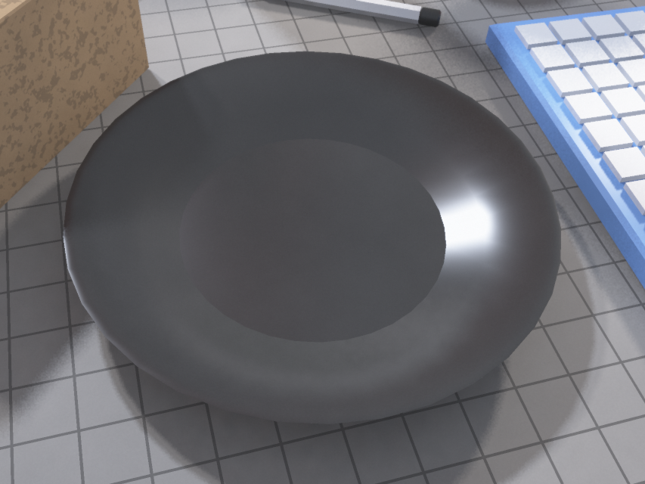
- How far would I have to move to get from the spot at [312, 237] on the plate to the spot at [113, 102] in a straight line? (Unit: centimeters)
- About 12.8 centimeters apart.
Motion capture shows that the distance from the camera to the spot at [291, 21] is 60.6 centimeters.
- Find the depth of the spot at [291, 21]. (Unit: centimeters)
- It's 60.6 centimeters away.
